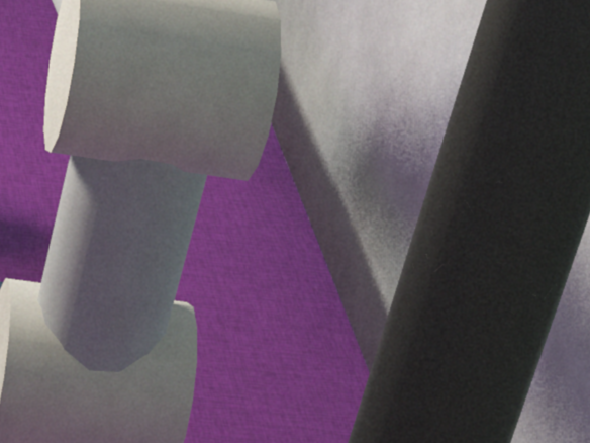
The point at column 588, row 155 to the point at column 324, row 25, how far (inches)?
45.7 inches

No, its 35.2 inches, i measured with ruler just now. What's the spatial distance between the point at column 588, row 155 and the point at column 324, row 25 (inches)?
35.2 inches

